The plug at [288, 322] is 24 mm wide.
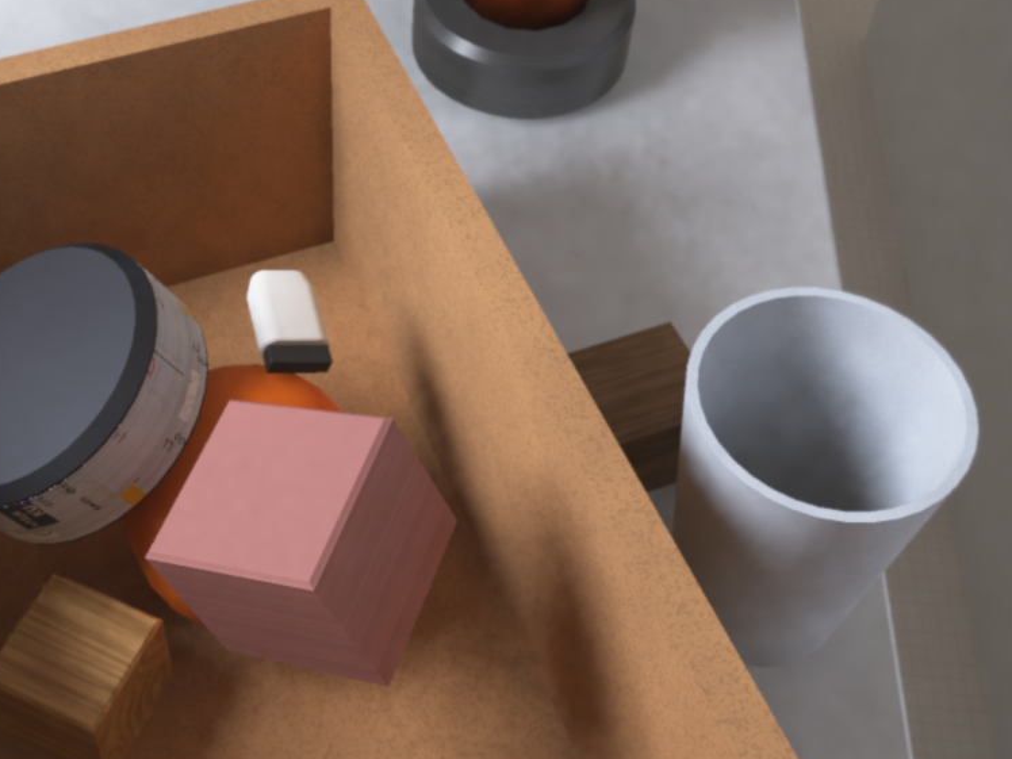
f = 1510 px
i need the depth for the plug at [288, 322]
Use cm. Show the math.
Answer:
Actual size: about 2.4 cm (your figure)
Edges: (254, 331), (323, 315)
Size in the image = sqrt((323 - 254)^2 + (331 - 315)^2) = 71 px
Distance from the camera = focal length * actual size / size in the image = 1510 * 2.4 / 71 = 51.0 cm
